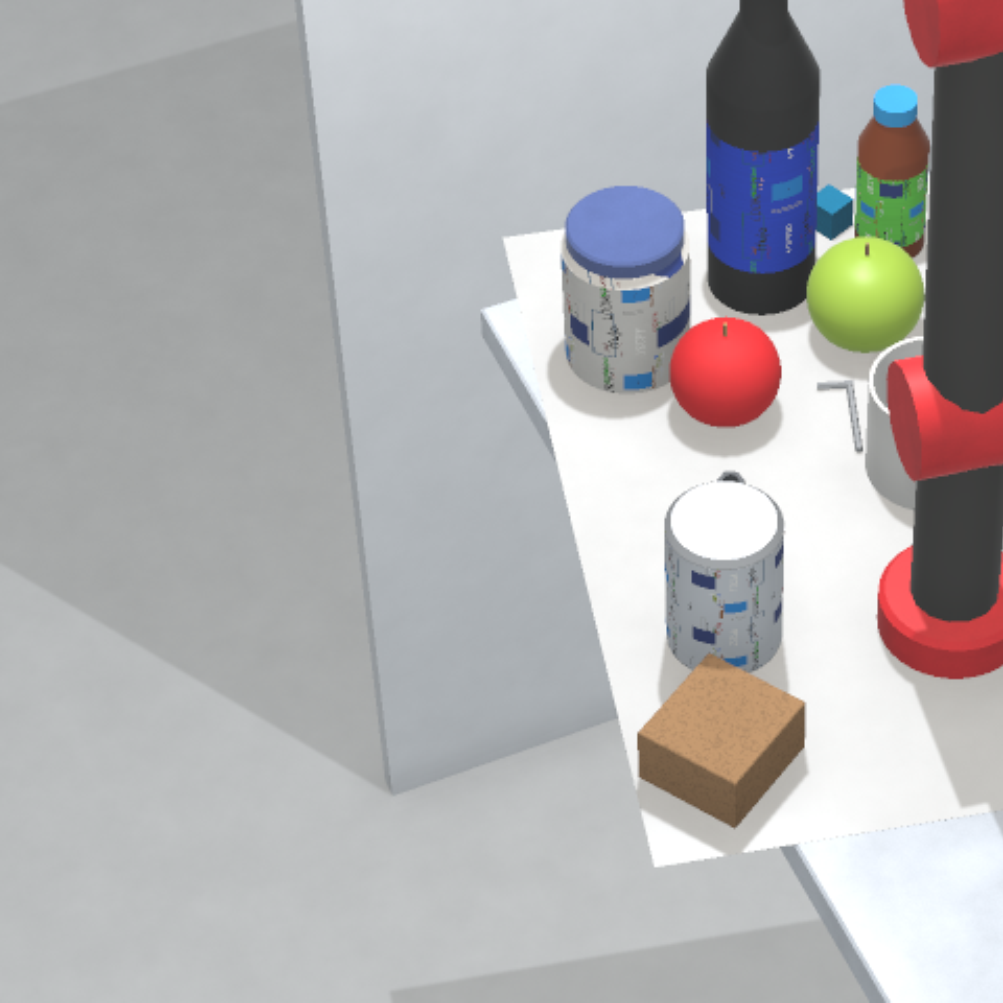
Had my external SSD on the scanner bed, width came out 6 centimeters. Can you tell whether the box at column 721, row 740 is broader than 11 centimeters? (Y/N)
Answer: N
